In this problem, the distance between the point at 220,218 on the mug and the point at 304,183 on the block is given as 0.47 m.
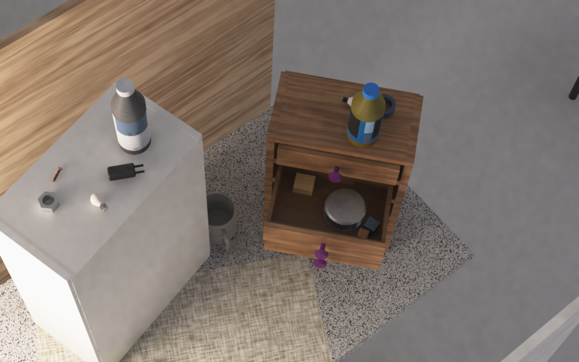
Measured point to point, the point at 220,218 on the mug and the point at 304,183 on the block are 0.47 m apart.
